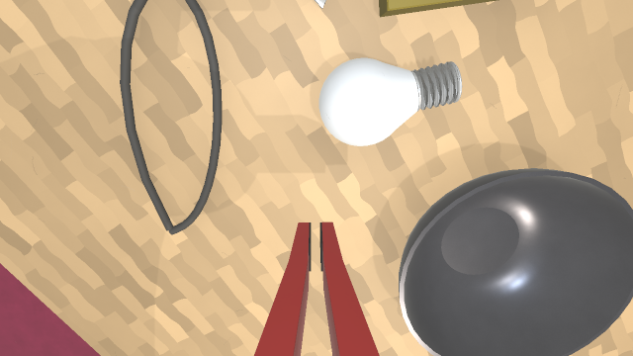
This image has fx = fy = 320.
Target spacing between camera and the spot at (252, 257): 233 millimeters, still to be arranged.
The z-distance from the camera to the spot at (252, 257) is 269 millimeters.
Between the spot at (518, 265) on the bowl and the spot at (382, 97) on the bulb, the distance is 199 millimeters.
